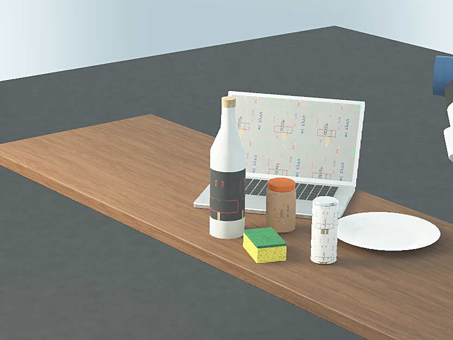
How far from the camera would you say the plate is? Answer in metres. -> 2.9
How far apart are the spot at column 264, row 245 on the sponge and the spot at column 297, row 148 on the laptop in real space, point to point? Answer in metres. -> 0.54
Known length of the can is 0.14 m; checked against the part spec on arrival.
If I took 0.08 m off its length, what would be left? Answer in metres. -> 0.06
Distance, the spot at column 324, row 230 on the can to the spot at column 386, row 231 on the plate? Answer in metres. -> 0.26
